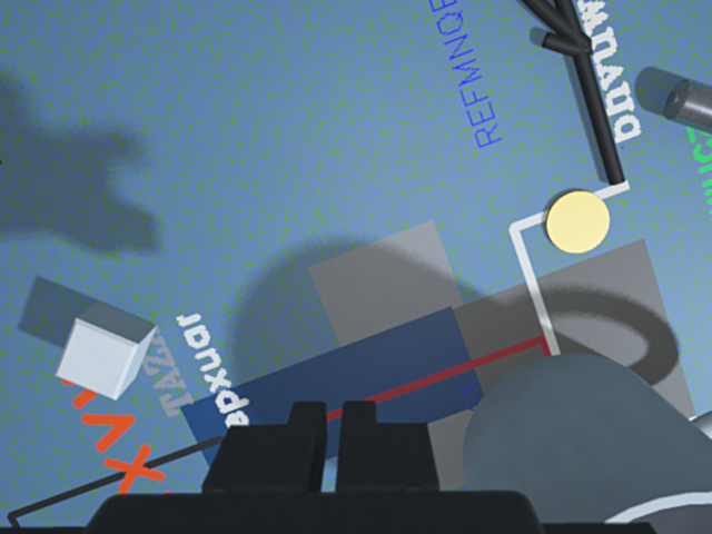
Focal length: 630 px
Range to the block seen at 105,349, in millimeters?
221 mm.

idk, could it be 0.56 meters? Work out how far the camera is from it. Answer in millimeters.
221 mm.

